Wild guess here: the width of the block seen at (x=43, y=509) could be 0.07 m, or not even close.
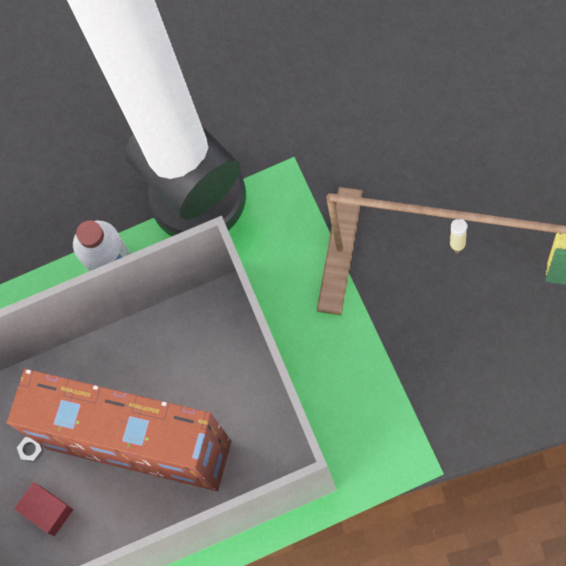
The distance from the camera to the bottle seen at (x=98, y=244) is 1.54 m.
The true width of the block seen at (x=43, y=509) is 0.04 m.
